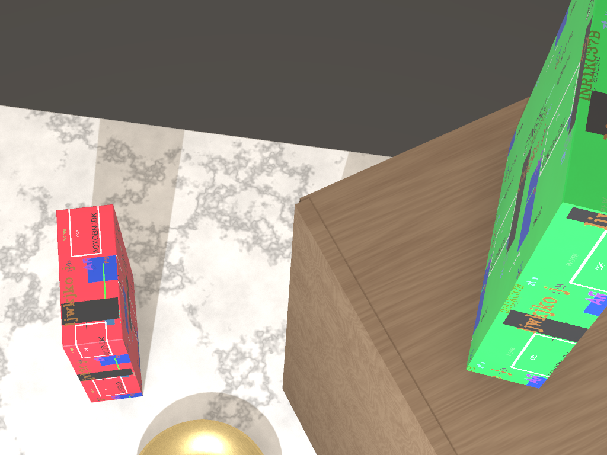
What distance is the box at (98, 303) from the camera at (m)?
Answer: Around 1.109 meters
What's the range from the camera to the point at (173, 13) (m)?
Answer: Around 2.407 meters
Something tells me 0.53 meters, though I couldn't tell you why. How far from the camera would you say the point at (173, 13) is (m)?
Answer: Around 2.407 meters
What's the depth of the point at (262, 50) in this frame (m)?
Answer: Around 2.373 meters
